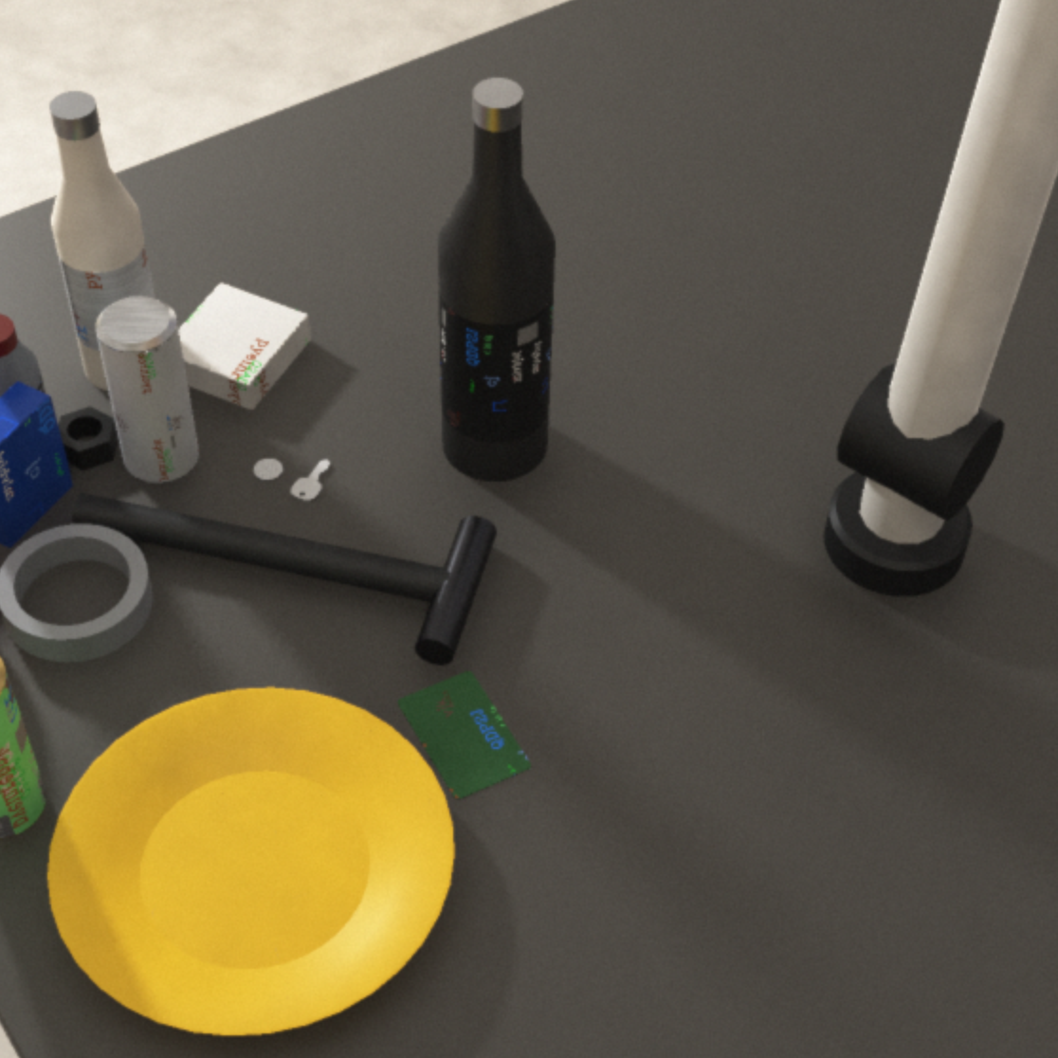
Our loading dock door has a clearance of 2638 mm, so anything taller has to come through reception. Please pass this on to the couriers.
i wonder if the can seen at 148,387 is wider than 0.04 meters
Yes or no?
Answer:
yes
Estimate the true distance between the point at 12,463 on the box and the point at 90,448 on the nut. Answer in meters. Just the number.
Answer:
0.08
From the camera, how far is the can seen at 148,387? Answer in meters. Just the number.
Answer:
1.26
